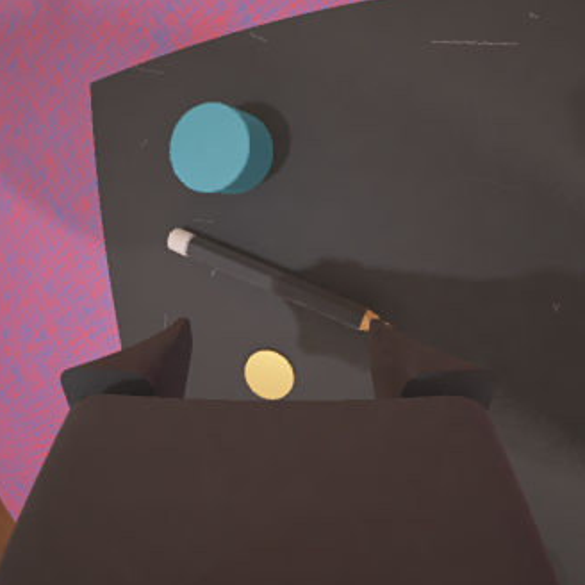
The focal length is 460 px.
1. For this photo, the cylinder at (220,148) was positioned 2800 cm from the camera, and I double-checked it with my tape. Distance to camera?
It looks closer to 16.7 cm, so I'd double-check that 2800 cm.
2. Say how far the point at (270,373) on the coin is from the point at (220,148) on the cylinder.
9.9 cm
